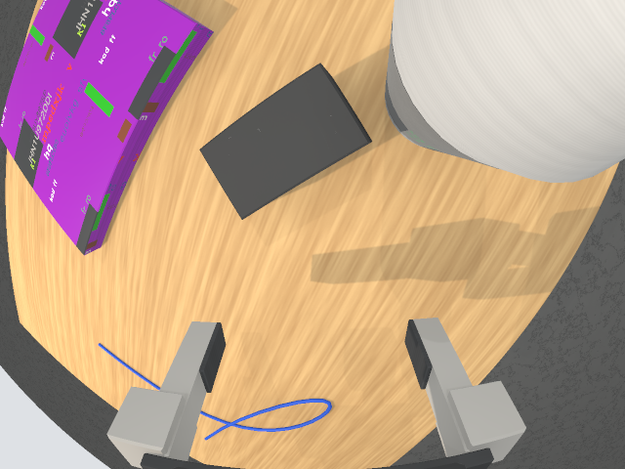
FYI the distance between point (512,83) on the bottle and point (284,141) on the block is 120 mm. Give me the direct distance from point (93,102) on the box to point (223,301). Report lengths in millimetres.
175 mm
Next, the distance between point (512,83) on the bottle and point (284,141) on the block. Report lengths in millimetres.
120 mm
